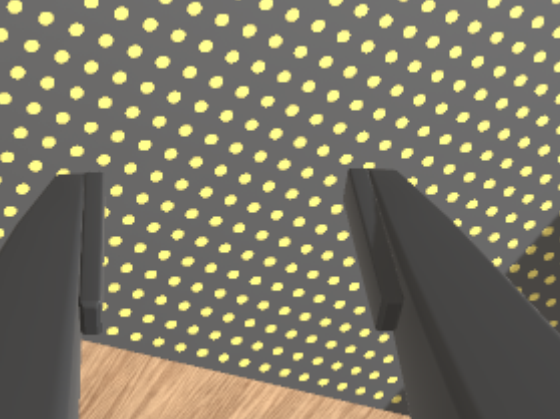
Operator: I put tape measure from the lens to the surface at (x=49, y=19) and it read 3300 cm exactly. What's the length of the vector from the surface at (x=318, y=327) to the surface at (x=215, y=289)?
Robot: Straight line: 7.1 cm.
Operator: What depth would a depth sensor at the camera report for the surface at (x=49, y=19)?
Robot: About 37.4 cm, going by the photo. Is 3300 cm a typo?
